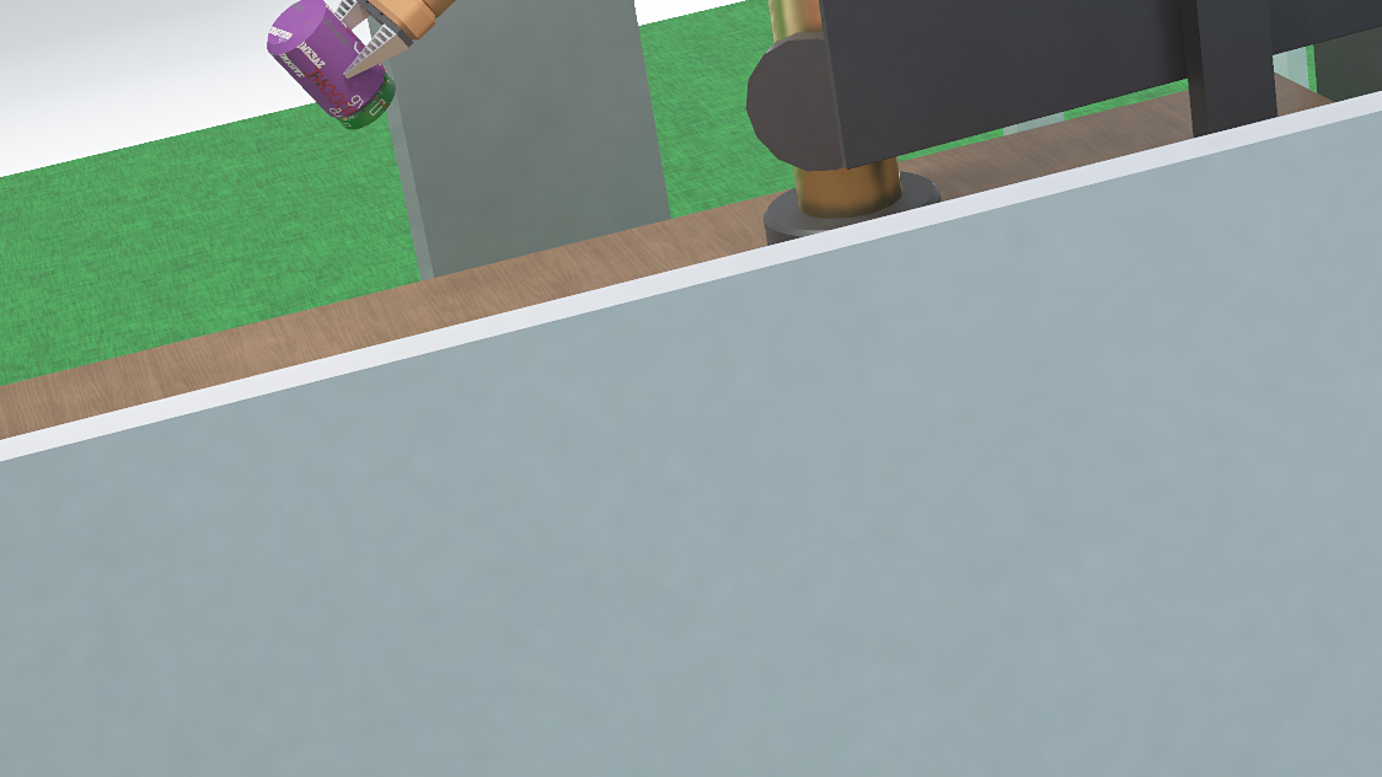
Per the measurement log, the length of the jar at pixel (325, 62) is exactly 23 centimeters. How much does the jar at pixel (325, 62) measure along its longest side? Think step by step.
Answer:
Actual span = 23.0 cm (given)
No estimate is needed, so the answer is 23.0 cm.
